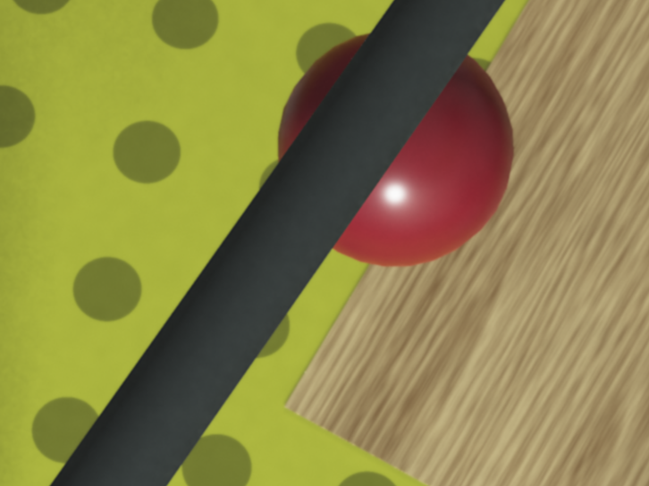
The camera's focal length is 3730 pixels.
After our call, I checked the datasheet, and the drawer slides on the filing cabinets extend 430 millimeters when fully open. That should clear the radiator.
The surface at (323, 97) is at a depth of 659 millimeters.
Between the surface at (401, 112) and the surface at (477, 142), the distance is 29 millimeters.
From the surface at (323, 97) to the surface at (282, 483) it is 352 millimeters.
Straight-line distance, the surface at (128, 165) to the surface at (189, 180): 17 millimeters.
